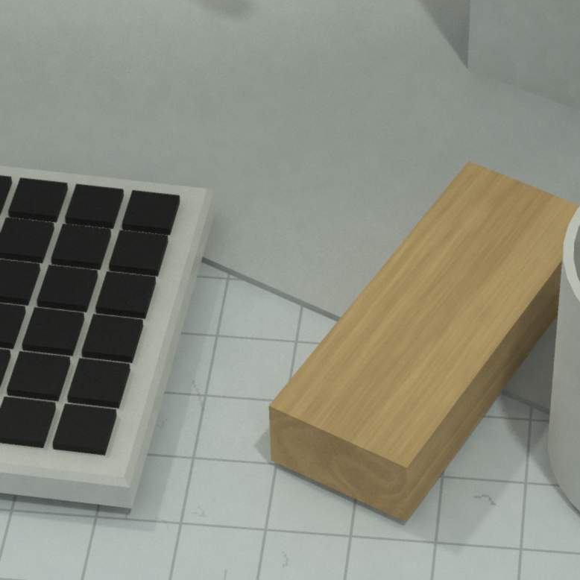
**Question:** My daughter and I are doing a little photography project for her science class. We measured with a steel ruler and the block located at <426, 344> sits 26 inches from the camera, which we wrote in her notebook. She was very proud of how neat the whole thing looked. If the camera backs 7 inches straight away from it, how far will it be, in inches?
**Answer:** 33

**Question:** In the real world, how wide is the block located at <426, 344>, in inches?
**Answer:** 2

